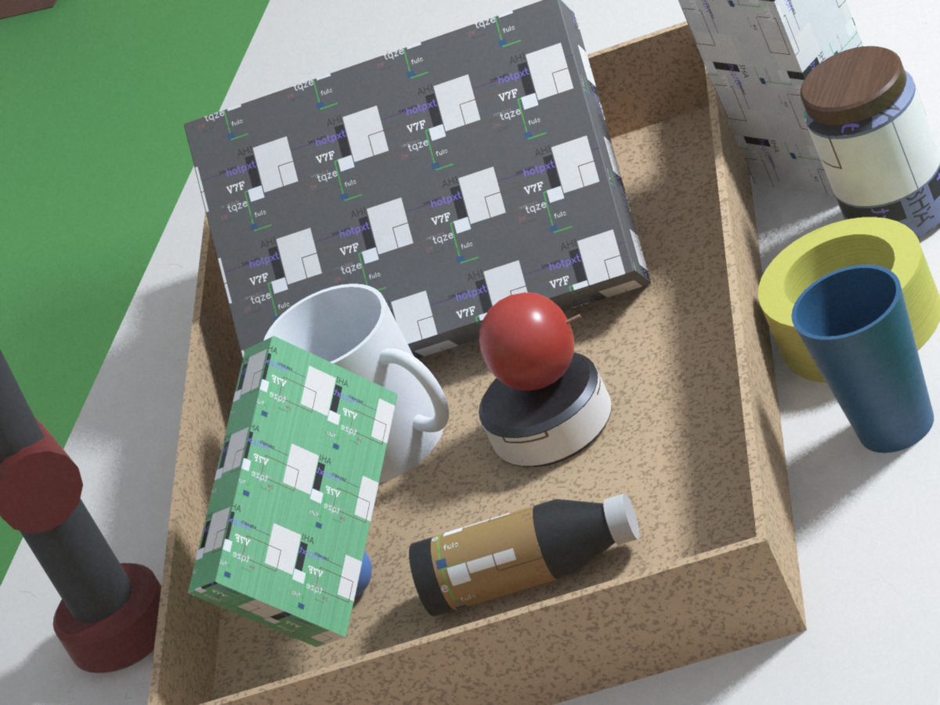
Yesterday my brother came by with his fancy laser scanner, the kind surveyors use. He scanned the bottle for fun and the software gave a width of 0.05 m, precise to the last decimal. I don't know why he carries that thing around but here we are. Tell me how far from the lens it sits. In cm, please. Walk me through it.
Actual size = 5.0 cm (your figure)
Endpoints: (513, 511), (536, 585)
Size in pixels = sqrt((536 - 513)^2 + (585 - 511)^2) = 77 px
Focal length: about 3270 px
Depth = focal length * actual size / size in pixels = 3270 * 5.0 / 77 = 212.3 cm
